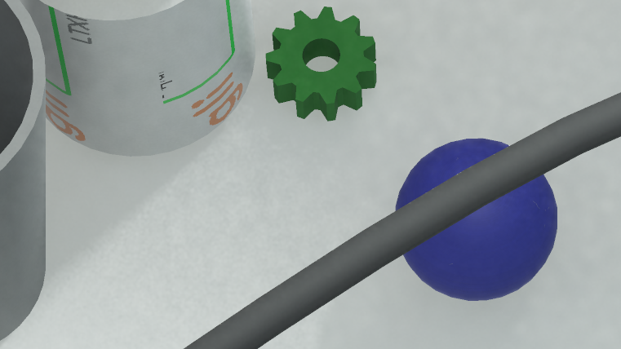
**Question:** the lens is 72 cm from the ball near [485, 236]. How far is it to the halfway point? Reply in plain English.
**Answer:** It works out to 36 cm.

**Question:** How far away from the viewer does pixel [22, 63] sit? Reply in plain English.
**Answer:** The camera is 70 cm from pixel [22, 63].

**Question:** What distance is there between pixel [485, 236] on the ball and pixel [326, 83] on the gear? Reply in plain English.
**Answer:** I get 6 cm.

